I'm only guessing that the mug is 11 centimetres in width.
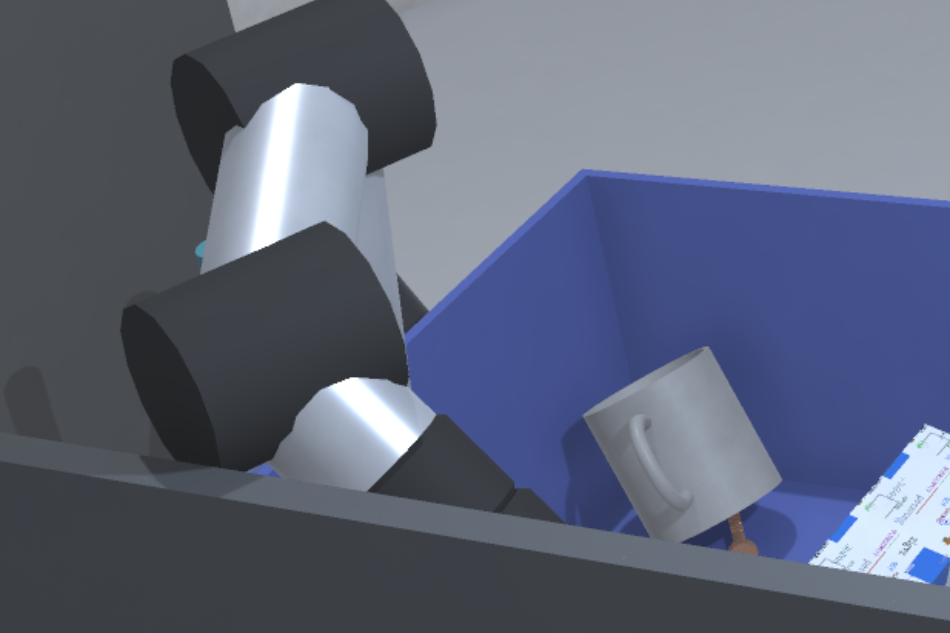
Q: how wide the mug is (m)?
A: About 0.09 m.
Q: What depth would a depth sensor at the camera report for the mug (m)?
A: About 2.38 m.
